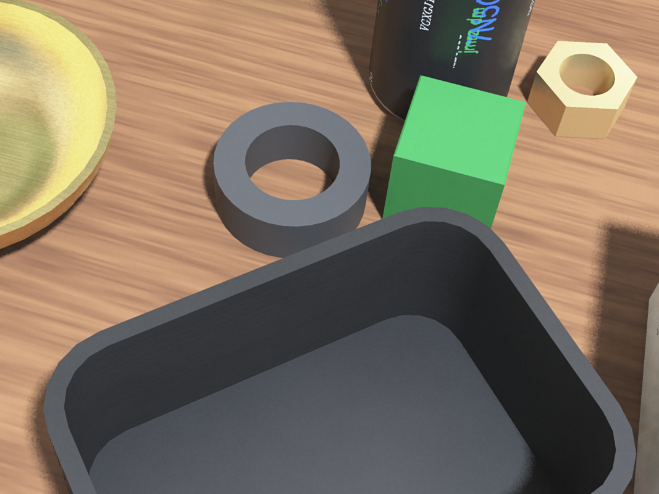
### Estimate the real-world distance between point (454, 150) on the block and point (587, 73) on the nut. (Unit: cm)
Looks like 9.1 cm.

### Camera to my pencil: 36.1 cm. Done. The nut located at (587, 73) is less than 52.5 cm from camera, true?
yes

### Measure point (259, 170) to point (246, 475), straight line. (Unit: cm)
The distance is about 11.6 cm.

